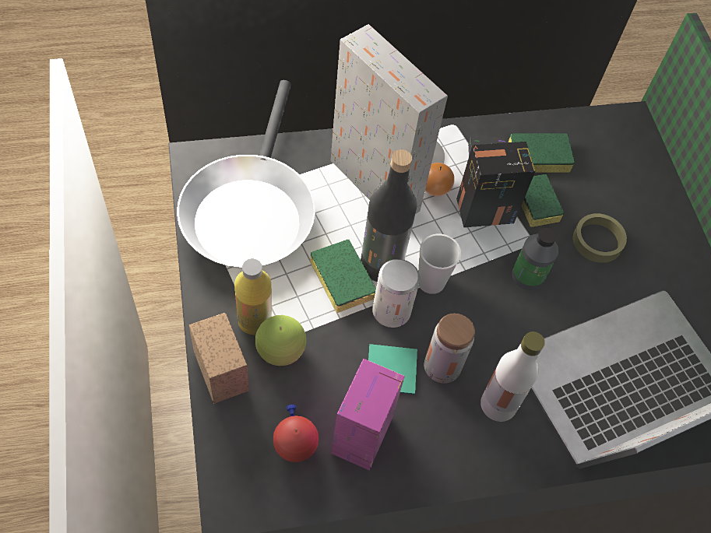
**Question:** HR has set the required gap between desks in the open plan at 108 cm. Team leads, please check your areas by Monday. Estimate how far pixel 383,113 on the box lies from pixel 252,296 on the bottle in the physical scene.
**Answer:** 36 cm.

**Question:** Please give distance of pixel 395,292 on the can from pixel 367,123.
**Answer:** 30 cm.

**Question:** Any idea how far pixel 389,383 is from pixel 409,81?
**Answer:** 47 cm.

